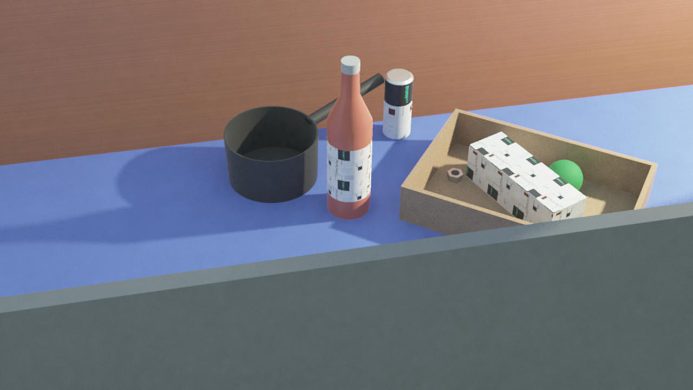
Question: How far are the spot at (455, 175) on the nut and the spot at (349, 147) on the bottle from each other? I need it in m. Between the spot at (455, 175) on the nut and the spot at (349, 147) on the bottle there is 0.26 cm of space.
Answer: 0.26 cm can't be right. It looks like about 0.26 m.

